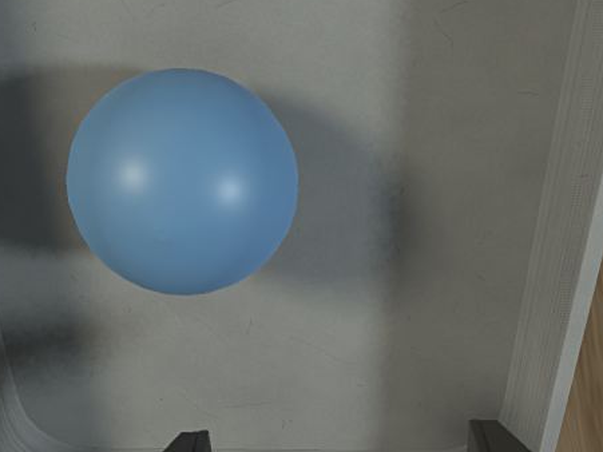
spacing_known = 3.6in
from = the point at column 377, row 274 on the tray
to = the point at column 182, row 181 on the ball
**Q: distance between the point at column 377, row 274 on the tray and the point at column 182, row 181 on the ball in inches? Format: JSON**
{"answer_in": 3.6}

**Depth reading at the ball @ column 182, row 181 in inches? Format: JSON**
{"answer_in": 5.9}

